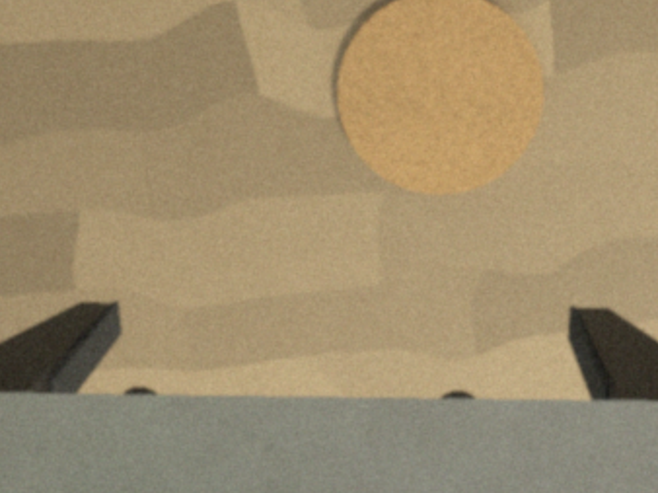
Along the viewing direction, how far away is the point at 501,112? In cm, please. It's roughly 37.9 cm from the lens.
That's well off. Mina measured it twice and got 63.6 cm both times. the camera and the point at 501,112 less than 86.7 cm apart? yes
